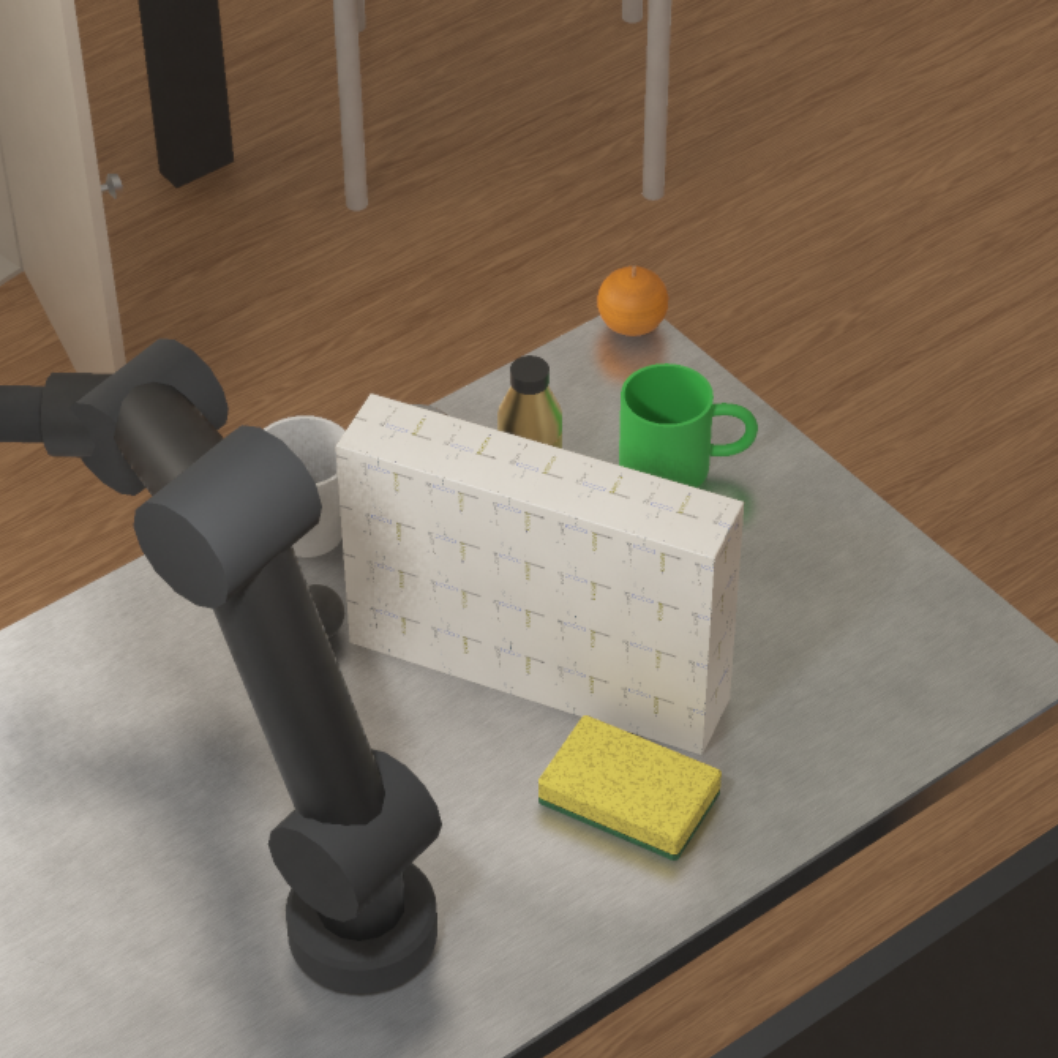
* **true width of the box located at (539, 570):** 0.3 meters.
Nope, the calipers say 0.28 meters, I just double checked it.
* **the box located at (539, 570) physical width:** 0.28 meters.
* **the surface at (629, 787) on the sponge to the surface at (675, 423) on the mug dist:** 0.31 meters.
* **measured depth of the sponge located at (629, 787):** 1.95 meters.
